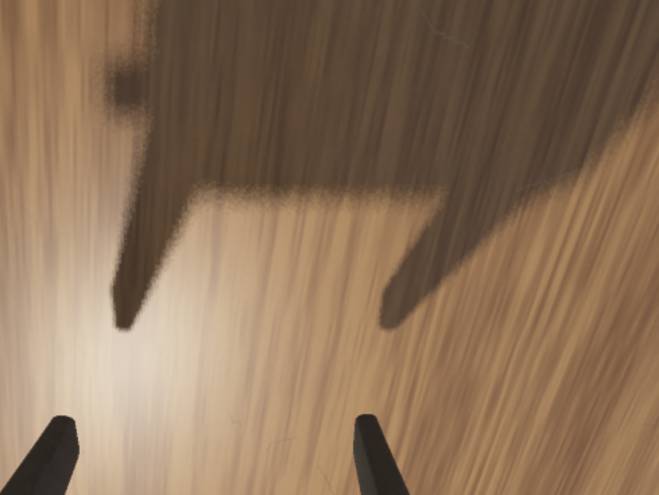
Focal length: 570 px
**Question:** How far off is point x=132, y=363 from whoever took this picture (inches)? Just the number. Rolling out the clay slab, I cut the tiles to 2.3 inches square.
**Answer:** 6.6

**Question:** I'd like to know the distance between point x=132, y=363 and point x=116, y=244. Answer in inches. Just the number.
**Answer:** 1.5

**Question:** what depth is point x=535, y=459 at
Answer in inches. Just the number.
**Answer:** 7.7

